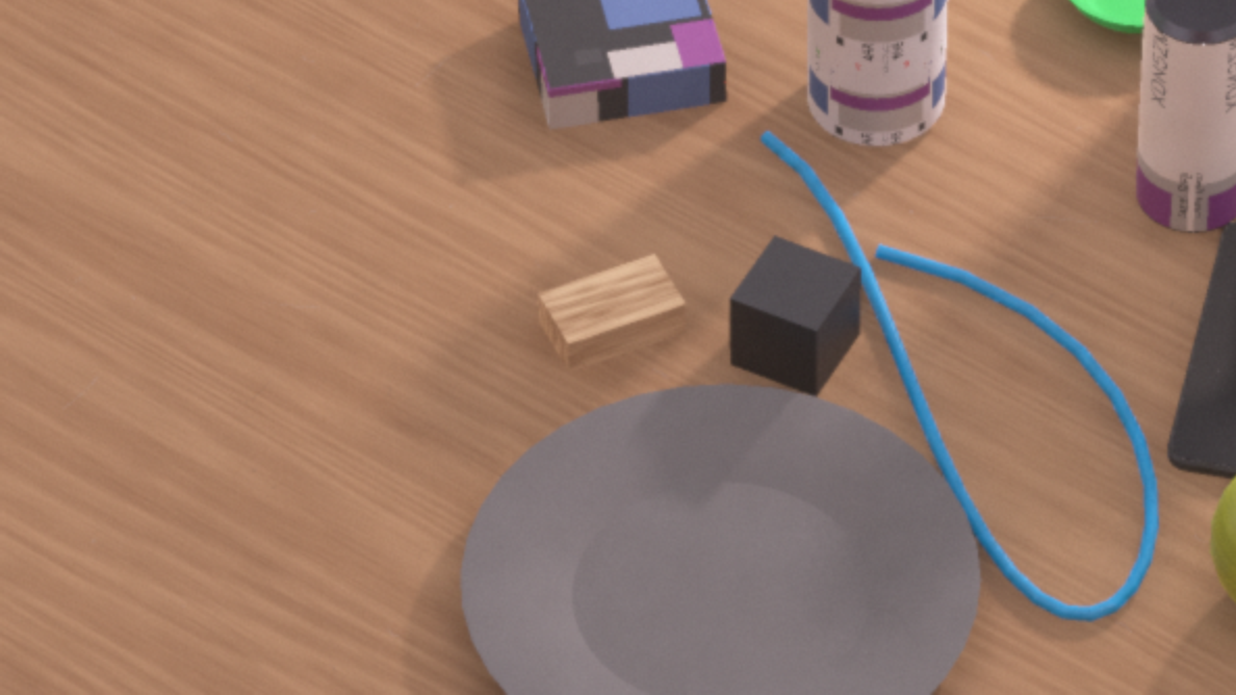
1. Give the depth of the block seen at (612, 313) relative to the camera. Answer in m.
3.5
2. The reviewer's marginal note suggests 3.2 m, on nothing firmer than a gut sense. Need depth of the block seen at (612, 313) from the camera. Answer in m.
3.5
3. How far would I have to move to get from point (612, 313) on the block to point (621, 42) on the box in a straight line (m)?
0.17
